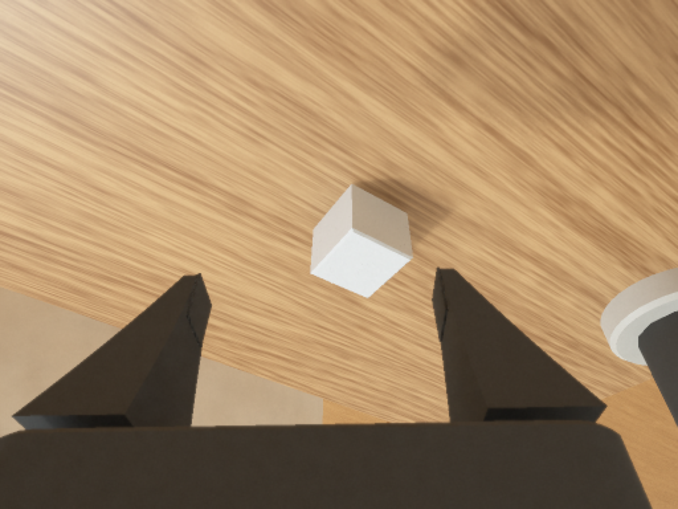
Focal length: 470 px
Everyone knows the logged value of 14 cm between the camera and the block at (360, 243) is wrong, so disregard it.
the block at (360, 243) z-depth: 23 cm
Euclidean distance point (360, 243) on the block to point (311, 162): 5 cm
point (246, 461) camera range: 8 cm
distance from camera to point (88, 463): 8 cm
